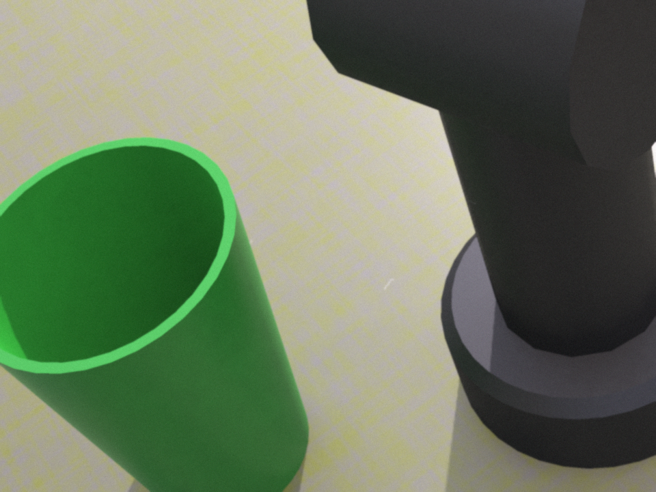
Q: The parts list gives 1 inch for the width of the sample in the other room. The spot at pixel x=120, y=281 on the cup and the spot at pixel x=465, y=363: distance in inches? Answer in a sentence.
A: The 3D distance between the spot at pixel x=120, y=281 on the cup and the spot at pixel x=465, y=363 comes to 4.1 inches.
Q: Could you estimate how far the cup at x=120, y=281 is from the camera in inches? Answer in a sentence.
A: The depth of the cup at x=120, y=281 is 14.7 inches.
